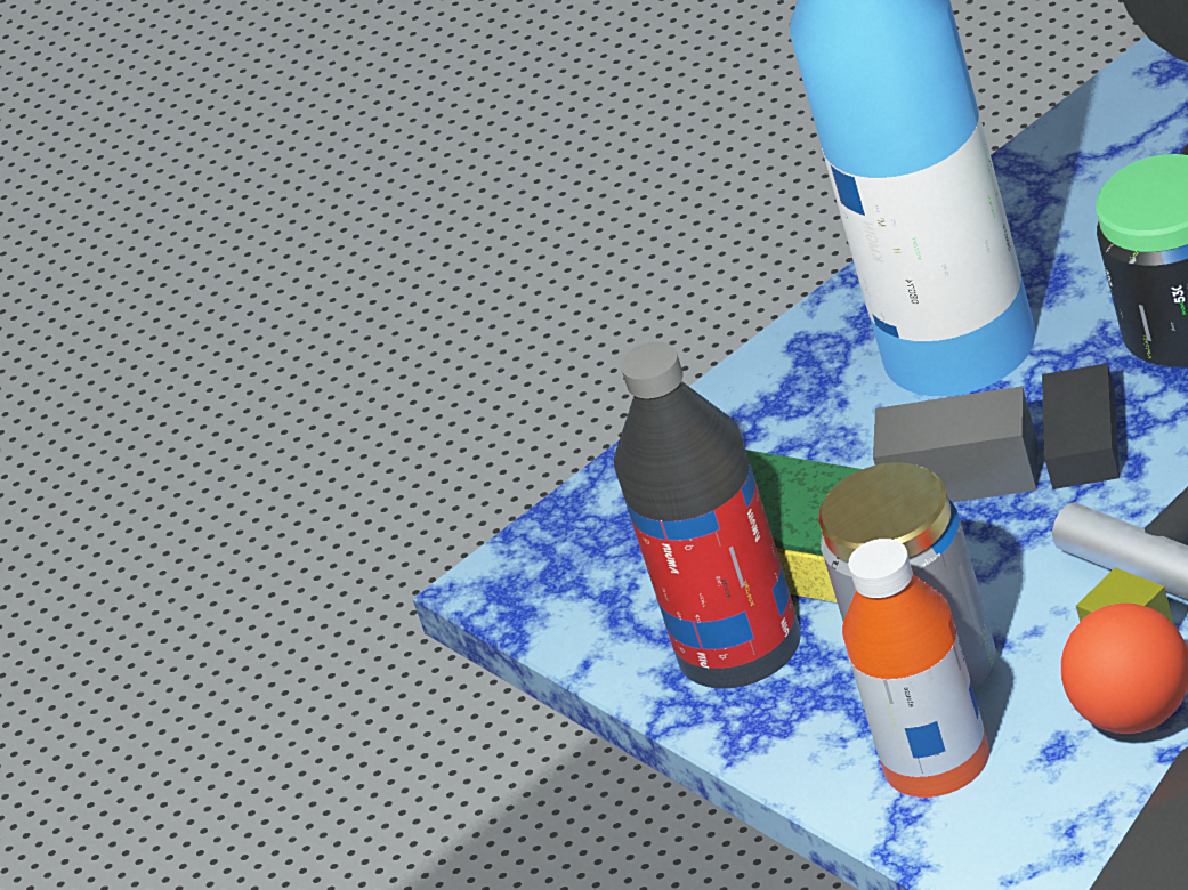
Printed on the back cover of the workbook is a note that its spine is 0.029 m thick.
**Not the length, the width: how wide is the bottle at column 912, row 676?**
Approx. 0.06 m.

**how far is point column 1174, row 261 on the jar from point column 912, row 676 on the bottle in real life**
Approx. 0.34 m.

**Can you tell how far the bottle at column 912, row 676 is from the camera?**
Approx. 2.85 m.

